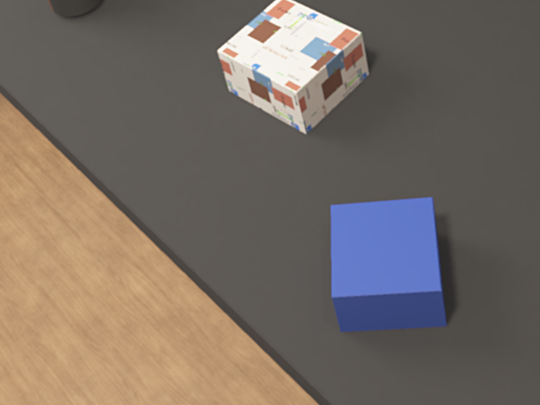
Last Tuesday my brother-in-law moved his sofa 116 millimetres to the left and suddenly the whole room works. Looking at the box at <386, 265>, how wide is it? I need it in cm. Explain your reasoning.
Distance from the camera ≈ 79.6 cm
Edges: (331, 270), (440, 261)
Span in pixels = √((440 - 331)² + (270 - 261)²) = 109 px
Focal length ≈ 1090 px
True span = distance from the camera × span in pixels / focal length = 79.6 × 109 / 1090 = 8.0 cm
